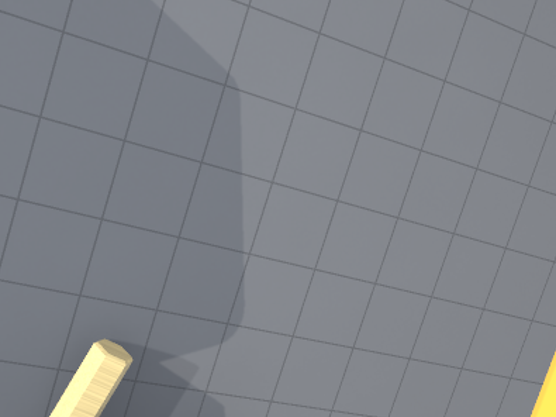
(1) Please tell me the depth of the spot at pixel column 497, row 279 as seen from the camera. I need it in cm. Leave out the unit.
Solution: 14.7
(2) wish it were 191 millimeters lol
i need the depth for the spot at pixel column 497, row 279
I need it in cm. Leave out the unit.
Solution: 14.7
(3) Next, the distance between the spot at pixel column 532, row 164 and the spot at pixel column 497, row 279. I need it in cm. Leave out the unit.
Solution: 2.8
